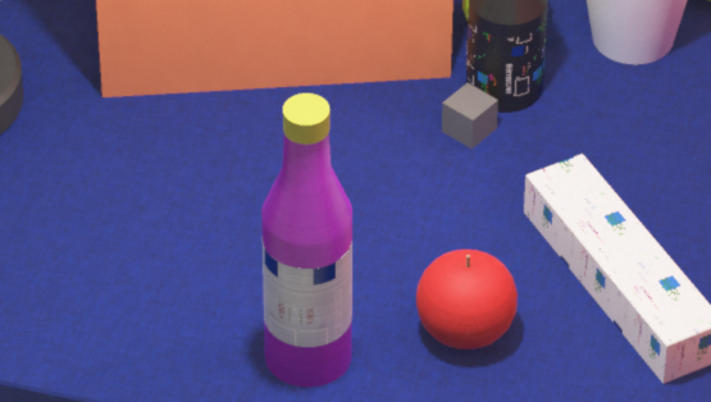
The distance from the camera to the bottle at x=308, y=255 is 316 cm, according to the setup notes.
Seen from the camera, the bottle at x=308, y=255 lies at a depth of 316 cm.
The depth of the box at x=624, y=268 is 332 cm.
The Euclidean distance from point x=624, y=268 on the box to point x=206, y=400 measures 41 cm.
